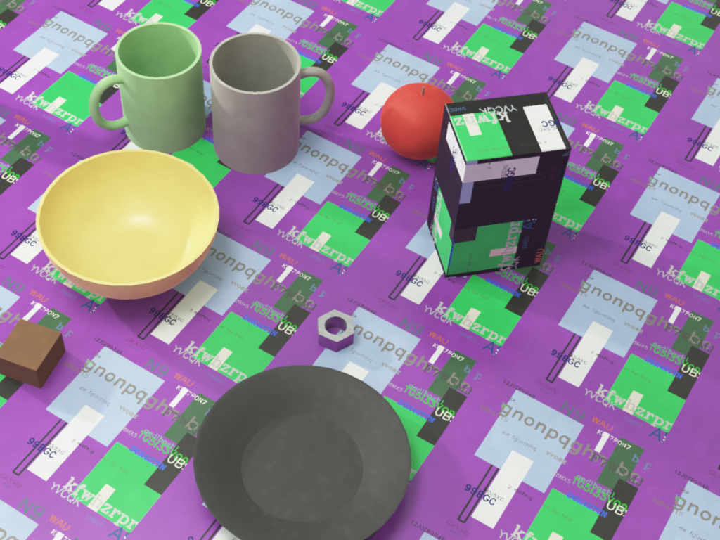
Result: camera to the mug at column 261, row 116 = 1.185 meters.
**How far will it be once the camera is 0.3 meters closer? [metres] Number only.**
0.885

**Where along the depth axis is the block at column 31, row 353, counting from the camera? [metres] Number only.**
1.063

